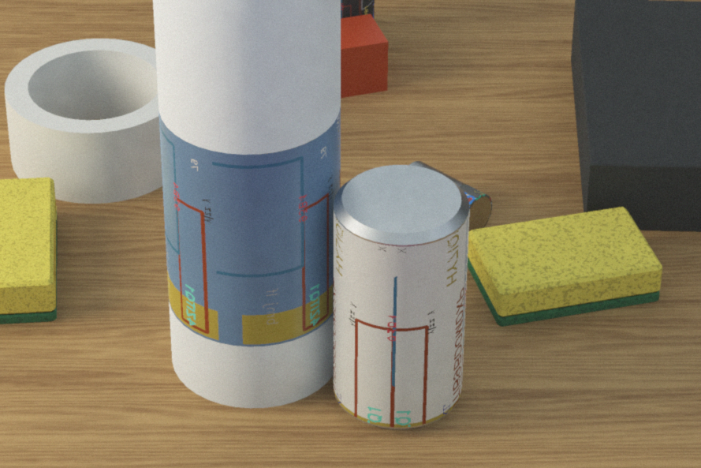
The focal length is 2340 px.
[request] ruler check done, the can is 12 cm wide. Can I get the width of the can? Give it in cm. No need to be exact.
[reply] 12 cm
